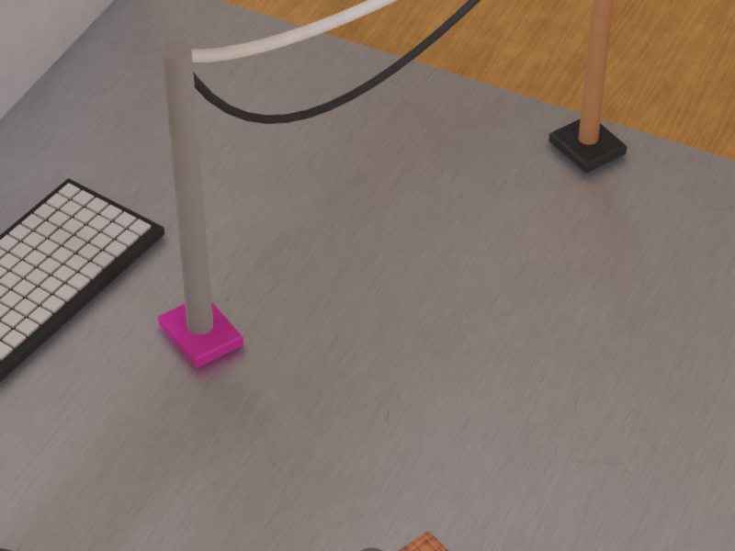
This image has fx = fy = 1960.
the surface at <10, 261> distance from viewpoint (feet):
6.5
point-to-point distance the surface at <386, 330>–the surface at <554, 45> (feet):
4.9
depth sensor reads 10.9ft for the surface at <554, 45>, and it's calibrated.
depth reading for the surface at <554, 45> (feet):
10.9
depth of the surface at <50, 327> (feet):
6.3
